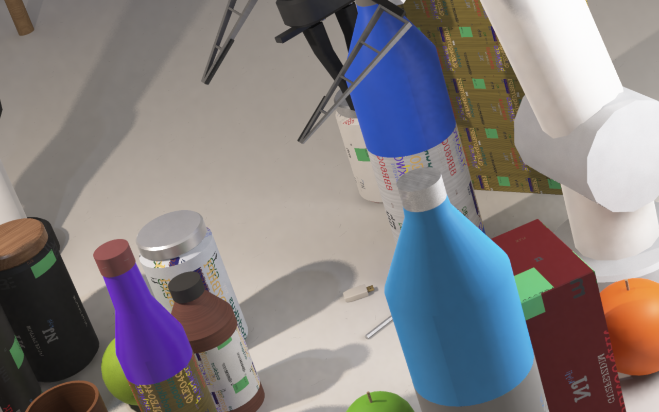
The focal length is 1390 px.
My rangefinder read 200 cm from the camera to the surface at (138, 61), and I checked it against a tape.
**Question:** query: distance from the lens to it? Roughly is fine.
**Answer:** 200 cm

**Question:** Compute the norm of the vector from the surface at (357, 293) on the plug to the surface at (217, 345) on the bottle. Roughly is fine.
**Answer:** 19 cm

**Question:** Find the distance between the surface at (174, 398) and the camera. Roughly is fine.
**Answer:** 109 cm

